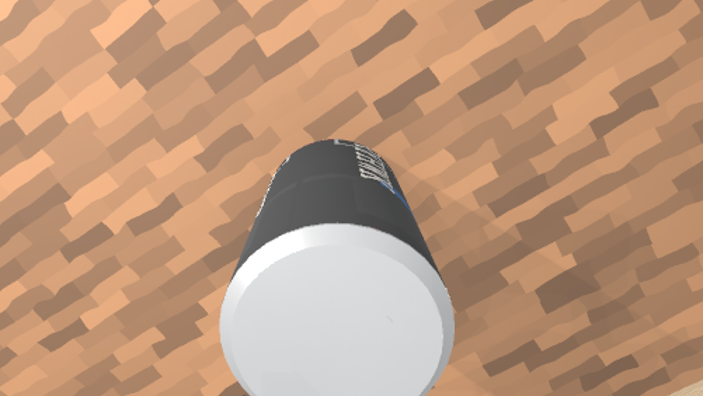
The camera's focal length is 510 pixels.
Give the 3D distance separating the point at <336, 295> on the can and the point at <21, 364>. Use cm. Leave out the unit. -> 24.3
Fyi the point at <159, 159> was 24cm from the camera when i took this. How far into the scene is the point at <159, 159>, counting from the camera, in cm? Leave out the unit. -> 24
